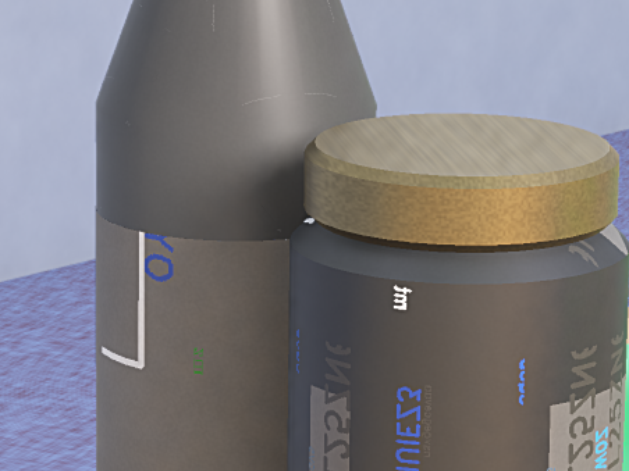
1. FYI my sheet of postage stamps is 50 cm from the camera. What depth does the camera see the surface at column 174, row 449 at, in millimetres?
around 775 mm
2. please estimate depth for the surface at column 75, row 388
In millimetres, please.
around 3546 mm
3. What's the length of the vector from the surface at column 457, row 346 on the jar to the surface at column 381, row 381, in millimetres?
around 17 mm
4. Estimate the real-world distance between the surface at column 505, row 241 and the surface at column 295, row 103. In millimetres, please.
around 77 mm
